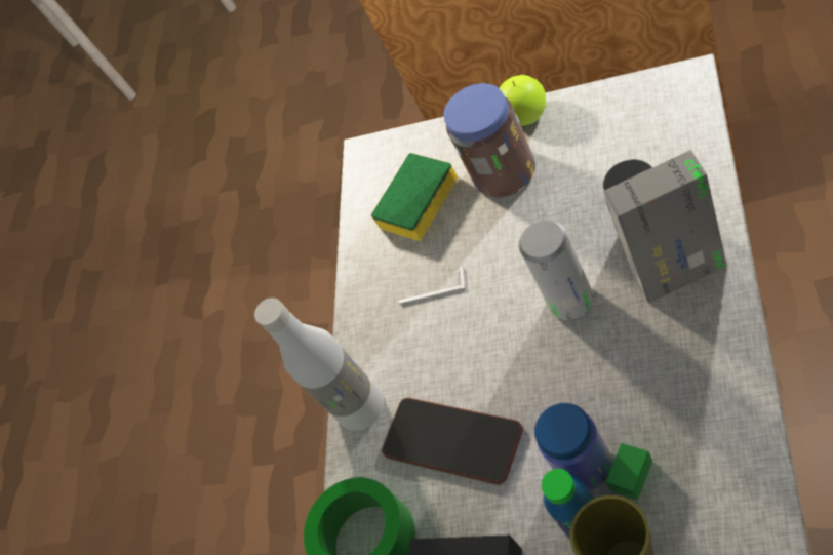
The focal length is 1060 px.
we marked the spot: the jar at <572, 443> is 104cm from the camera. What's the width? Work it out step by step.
Distance = 104.0 cm (as stated)
Edge pixels: (549, 463), (597, 430)
Size in pixels = sqrt((597 - 549)^2 + (463 - 430)^2) = 58 px
True size = distance * size in pixels / focal length = 104.0 * 58 / 1060 = 5.7 cm
